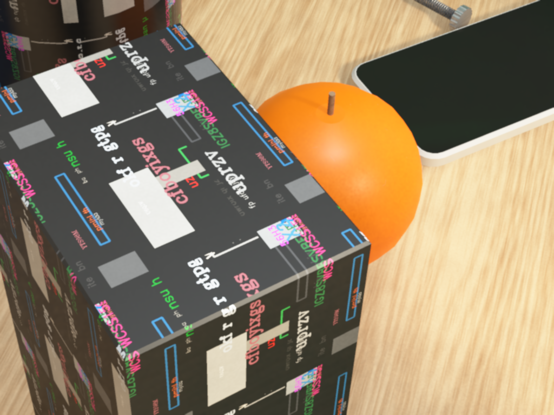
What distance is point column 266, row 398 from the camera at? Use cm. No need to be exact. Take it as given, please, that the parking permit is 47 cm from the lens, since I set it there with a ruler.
About 30 cm
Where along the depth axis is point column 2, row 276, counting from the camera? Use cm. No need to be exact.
About 36 cm
